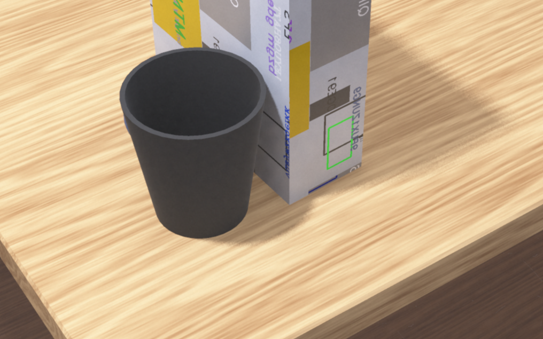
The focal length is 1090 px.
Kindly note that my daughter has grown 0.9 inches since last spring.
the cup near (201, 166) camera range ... 23.5 inches
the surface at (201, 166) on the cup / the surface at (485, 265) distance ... 49.4 inches
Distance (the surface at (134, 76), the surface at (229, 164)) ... 3 inches
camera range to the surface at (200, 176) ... 23.7 inches
